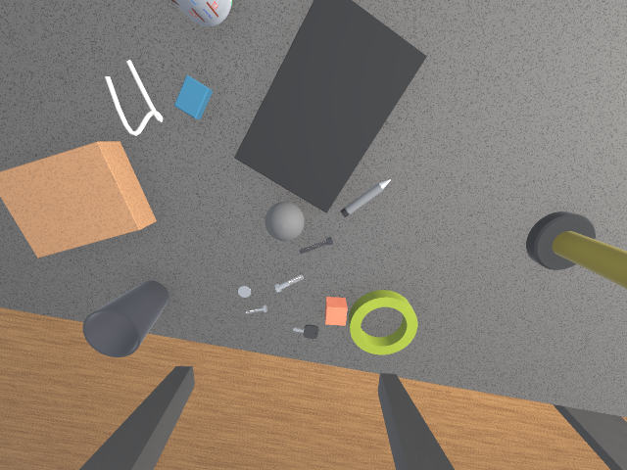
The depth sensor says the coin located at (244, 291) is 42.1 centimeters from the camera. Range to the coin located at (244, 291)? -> 42.1 centimeters
